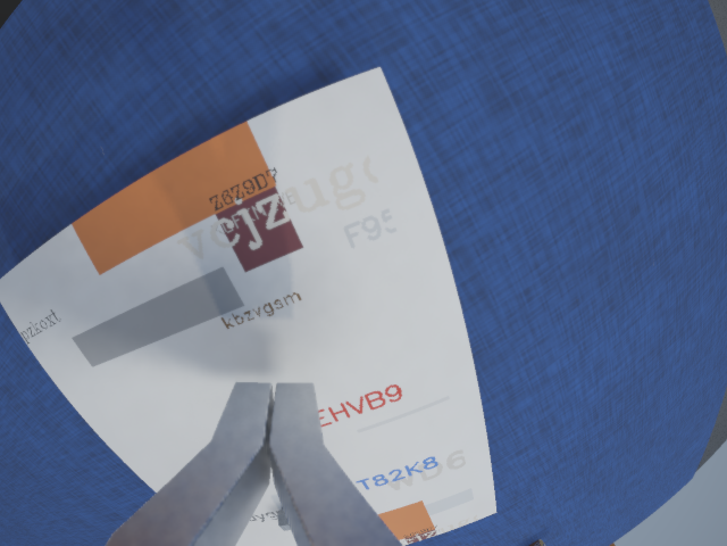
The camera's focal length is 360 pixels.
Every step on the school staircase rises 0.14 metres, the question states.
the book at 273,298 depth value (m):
0.1
